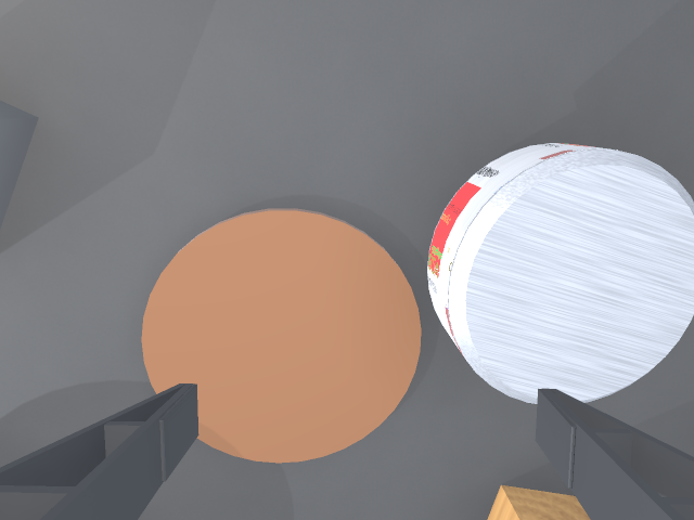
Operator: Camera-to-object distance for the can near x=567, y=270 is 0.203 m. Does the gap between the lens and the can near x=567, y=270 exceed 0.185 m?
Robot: yes
